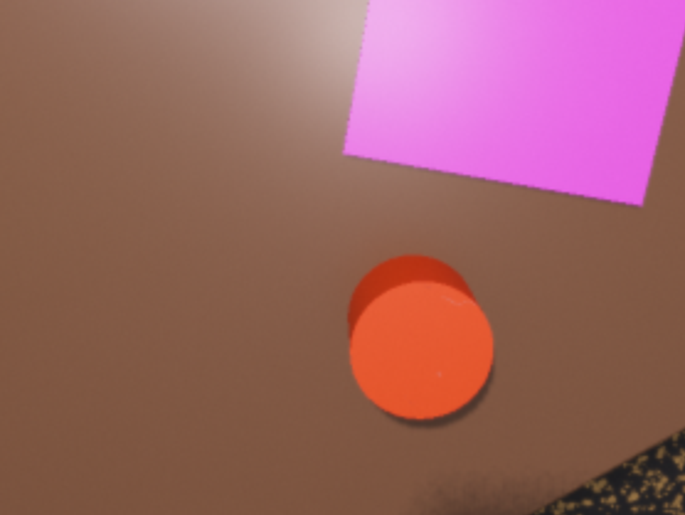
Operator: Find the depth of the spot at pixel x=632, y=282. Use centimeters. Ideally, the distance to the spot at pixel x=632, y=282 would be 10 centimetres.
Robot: Around 37.7 centimetres.
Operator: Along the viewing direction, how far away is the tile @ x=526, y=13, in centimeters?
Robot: It's about 35.2 centimetres away.
